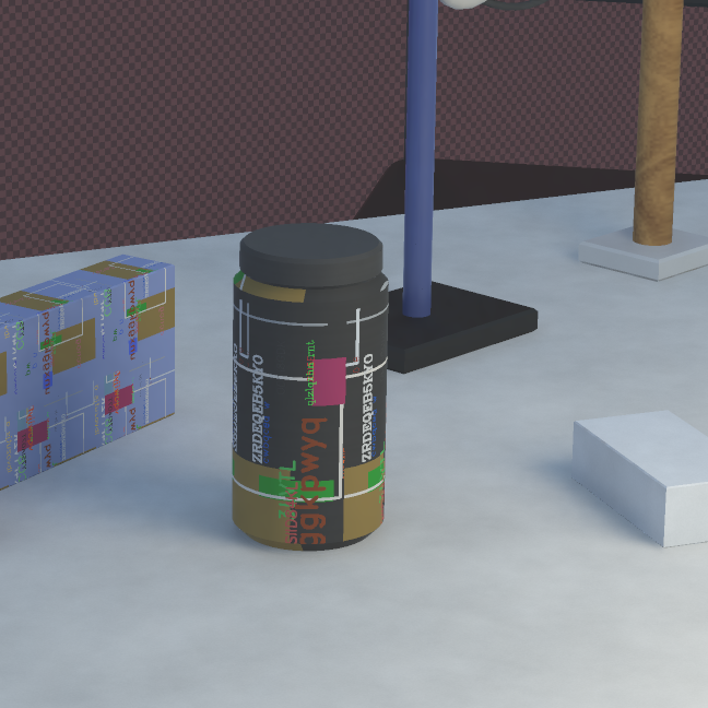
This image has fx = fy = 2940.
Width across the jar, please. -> Maybe 7 centimetres.
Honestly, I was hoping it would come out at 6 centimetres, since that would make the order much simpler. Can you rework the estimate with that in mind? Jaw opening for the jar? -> Something like 7 centimetres.
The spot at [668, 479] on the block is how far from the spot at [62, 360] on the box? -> 32 centimetres
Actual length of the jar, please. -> Somewhere around 16 centimetres.
